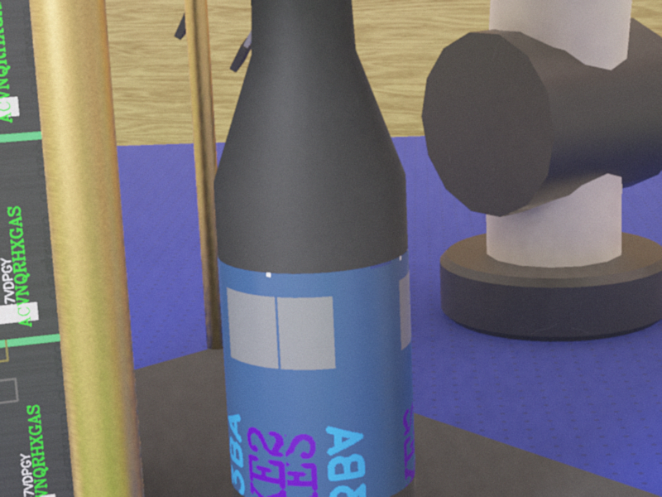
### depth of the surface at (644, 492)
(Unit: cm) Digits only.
53.5

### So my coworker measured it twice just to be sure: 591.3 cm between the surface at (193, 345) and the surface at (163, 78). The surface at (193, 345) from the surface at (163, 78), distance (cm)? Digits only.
591.3

